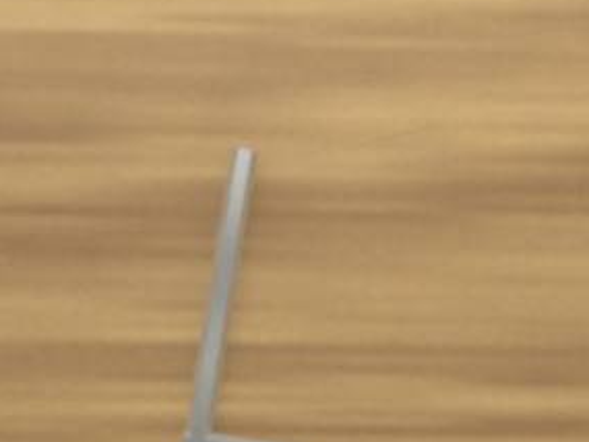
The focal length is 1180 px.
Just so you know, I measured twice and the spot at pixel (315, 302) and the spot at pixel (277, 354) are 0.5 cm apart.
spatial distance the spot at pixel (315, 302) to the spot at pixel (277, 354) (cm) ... 0.5
